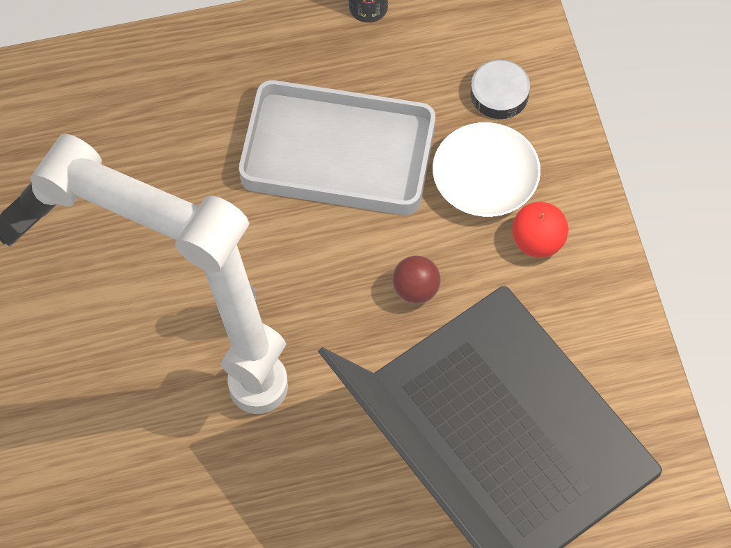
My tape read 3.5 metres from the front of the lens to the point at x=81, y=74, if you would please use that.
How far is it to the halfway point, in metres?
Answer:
1.75 metres.
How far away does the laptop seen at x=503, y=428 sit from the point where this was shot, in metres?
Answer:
3.17 metres.
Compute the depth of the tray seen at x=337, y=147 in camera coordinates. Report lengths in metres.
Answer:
3.42 metres.
